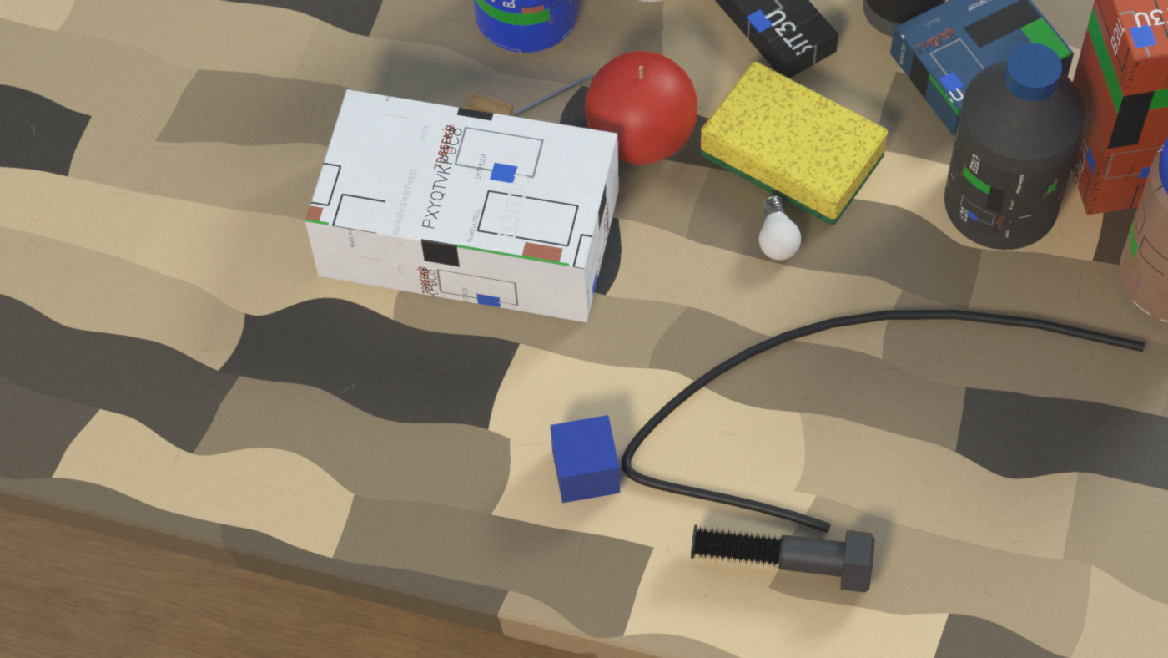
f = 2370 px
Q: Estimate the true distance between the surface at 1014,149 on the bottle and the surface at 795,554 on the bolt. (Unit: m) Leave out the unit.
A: 0.26
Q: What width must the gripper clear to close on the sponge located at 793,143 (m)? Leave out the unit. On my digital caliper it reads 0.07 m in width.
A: 0.07
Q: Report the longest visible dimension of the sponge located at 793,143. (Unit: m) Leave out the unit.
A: 0.1
